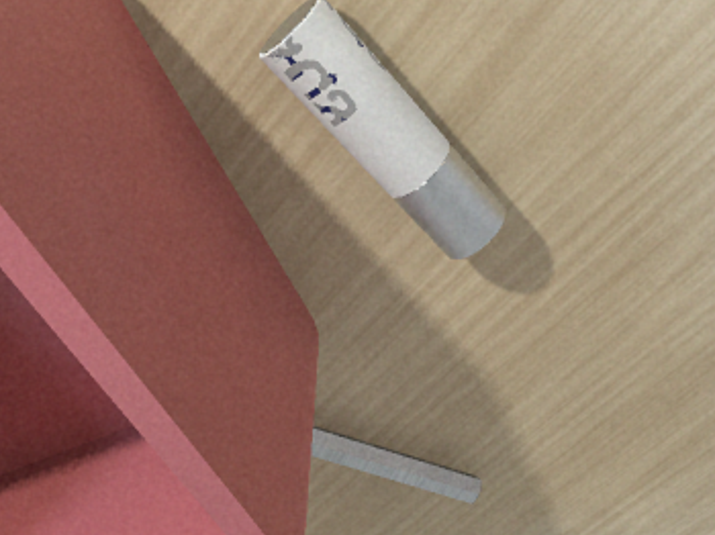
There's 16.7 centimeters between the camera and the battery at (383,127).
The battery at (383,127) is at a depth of 16.7 centimeters.
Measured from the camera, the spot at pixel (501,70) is 17.8 centimeters away.
